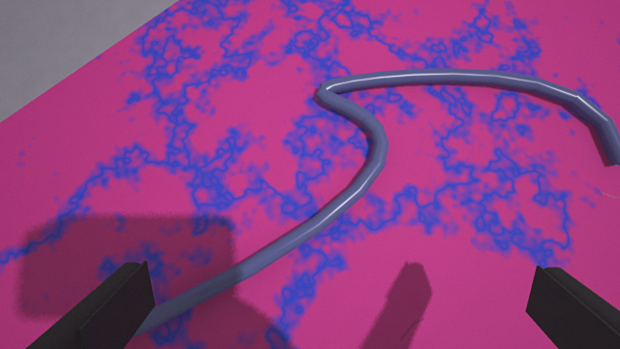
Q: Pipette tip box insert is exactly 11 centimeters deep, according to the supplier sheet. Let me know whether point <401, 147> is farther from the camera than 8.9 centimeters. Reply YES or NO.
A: YES
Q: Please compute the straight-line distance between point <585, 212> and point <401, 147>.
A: 8.4 centimeters
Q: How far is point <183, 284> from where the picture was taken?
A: 12 centimeters
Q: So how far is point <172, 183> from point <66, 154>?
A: 5 centimeters
